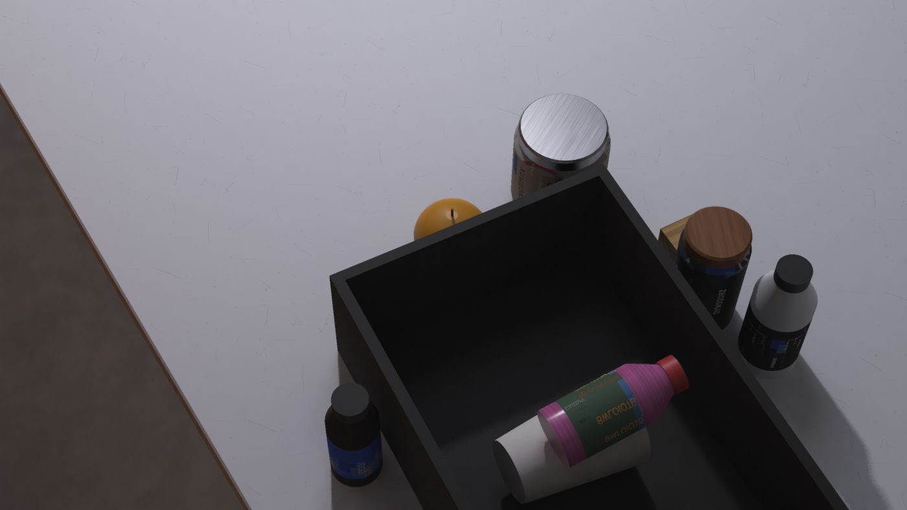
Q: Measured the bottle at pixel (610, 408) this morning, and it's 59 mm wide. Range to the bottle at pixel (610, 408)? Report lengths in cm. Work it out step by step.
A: Physical size: about 5.9 cm (your figure)
Opposite edges: (600, 377), (631, 434)
Size in pixels = sqrt((631 - 600)^2 + (434 - 377)^2) = 65 px
Focal length: about 1520 px
Depth = focal length * physical size / size in pixels = 1520 * 5.9 / 65 = 138.0 cm
